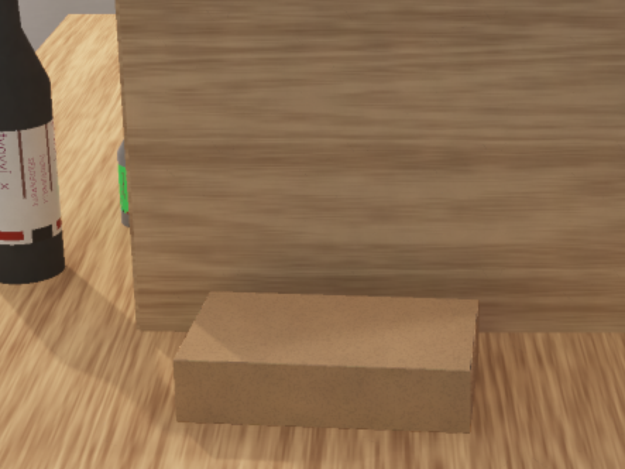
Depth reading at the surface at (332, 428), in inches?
47.2

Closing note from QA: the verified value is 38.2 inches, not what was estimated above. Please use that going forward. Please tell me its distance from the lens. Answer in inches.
38.2

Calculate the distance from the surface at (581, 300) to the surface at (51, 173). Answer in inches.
16.2

